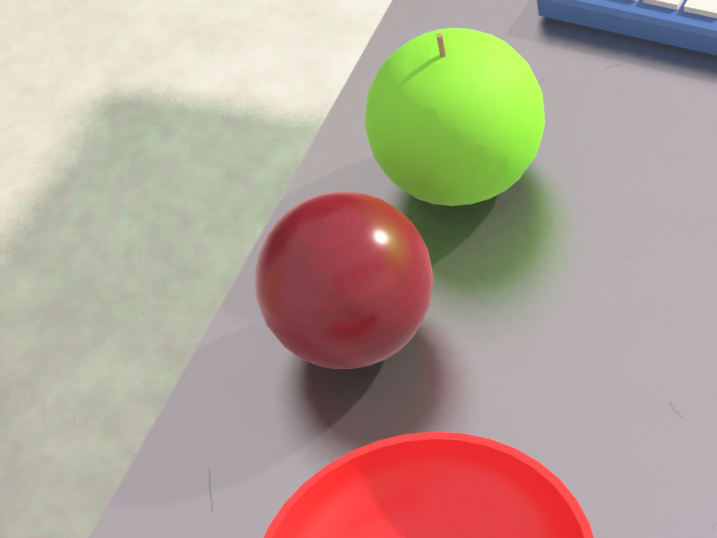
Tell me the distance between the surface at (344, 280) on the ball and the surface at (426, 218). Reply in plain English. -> The 3D distance between the surface at (344, 280) on the ball and the surface at (426, 218) comes to 10.2cm.
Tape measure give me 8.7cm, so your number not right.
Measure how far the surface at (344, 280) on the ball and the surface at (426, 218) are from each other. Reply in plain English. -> Measured in 3D, the distance from the surface at (344, 280) on the ball to the surface at (426, 218) is 8.7cm.
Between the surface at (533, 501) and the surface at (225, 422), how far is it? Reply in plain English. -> Going straight from the surface at (225, 422) to the surface at (533, 501) covers 11.1cm.
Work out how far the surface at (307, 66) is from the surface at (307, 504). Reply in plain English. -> The surface at (307, 66) and the surface at (307, 504) are 107.2cm apart.
